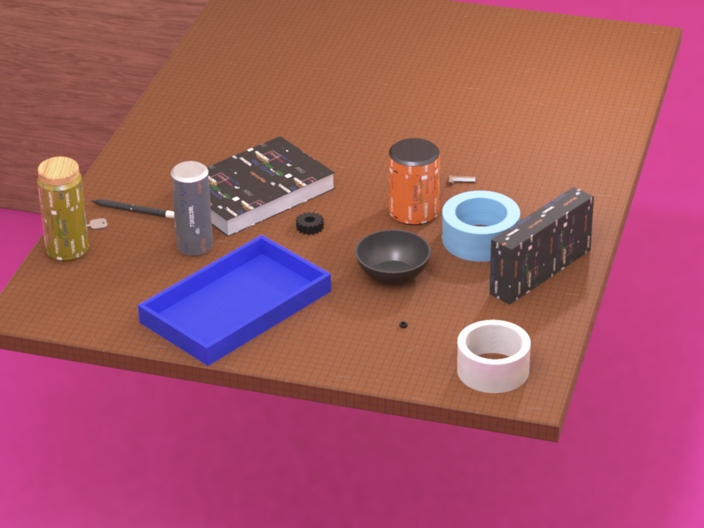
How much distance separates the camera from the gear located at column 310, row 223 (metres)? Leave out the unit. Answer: 2.99
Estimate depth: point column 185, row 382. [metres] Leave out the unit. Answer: 3.74
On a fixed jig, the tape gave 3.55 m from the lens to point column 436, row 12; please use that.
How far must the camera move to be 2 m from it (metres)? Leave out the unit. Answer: 1.55
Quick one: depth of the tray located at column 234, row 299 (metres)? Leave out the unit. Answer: 2.87
